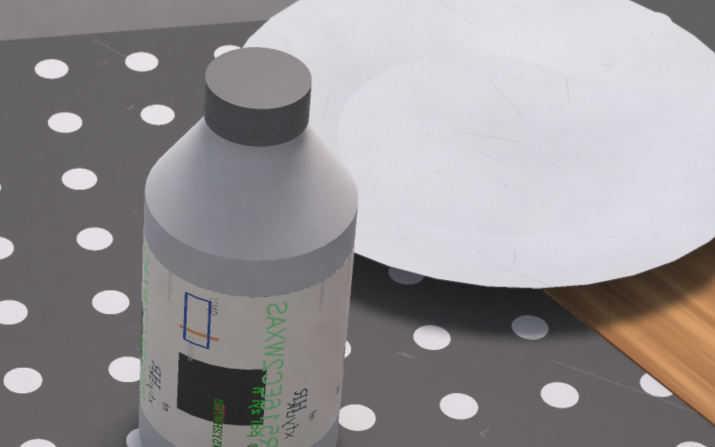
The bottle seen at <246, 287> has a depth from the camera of 29.2 inches.
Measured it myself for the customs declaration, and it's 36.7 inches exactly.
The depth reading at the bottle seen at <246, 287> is 36.7 inches.
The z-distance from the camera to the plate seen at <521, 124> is 46.8 inches.
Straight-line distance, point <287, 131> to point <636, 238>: 9.6 inches.
